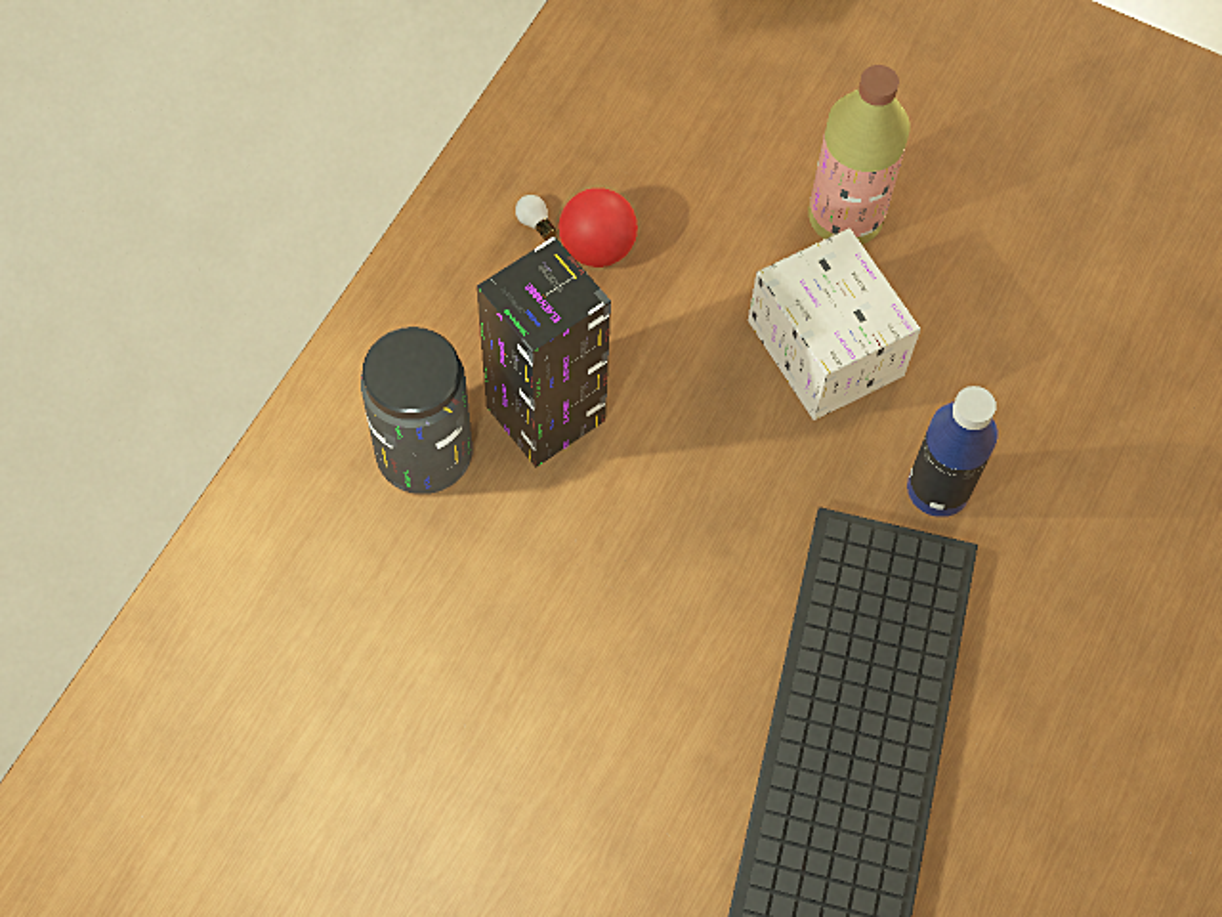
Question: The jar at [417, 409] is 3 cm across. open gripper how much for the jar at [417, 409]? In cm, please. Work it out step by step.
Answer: Real size = 3.0 cm (your figure)
Answer: 3.0 cm
